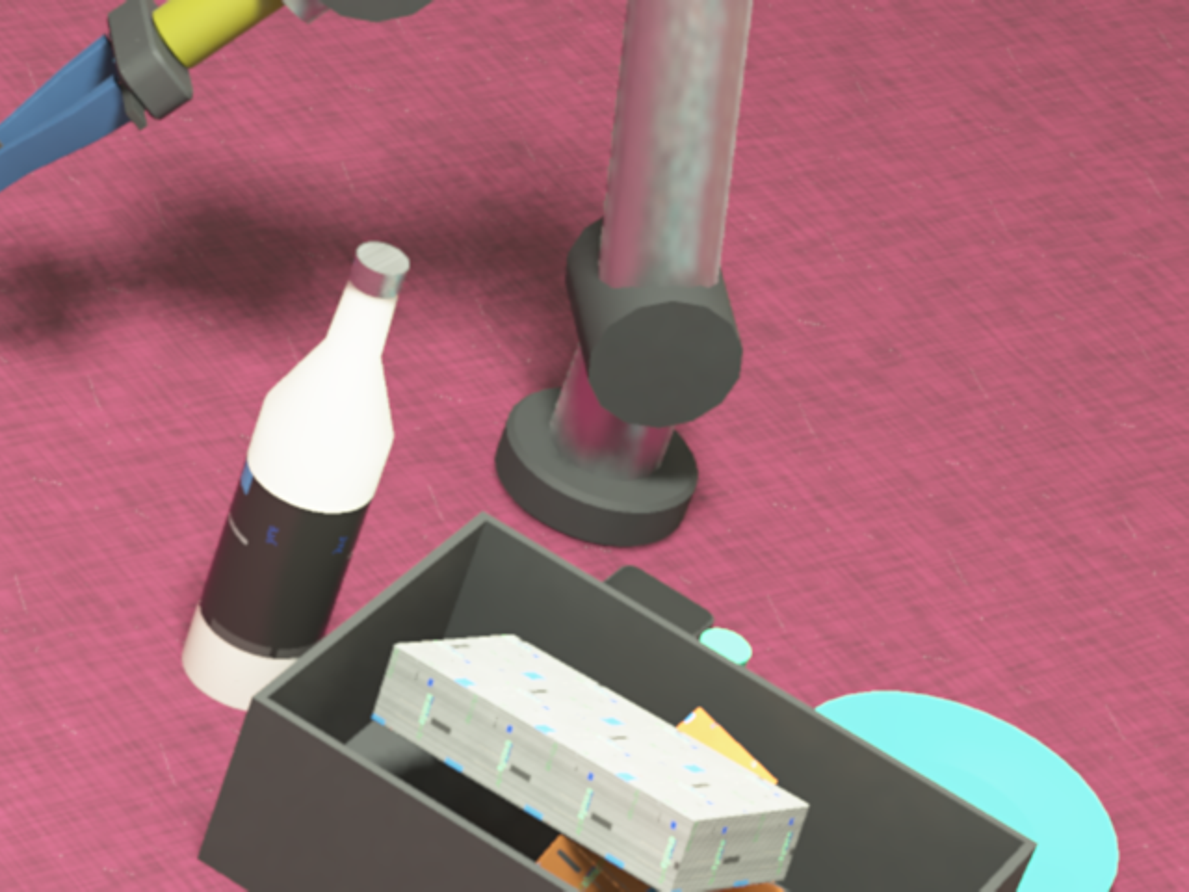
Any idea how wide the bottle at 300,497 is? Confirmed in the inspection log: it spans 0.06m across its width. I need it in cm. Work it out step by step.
Real span = 6.0 cm (from the question)
So the width is 6.0 cm.
